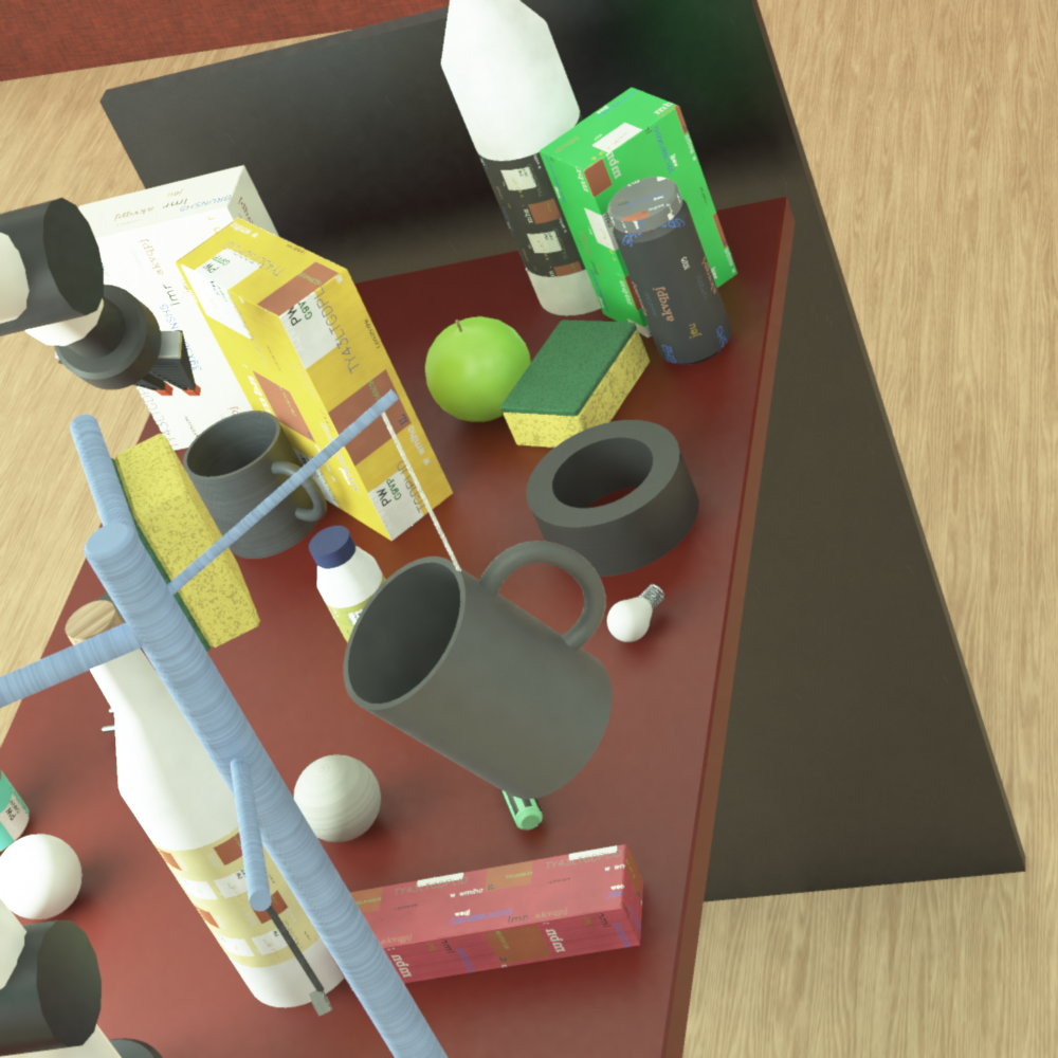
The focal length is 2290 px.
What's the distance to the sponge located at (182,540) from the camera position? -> 104.4 cm.
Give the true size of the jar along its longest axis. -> 14.9 cm.
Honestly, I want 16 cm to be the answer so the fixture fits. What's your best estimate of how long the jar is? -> 14.9 cm.
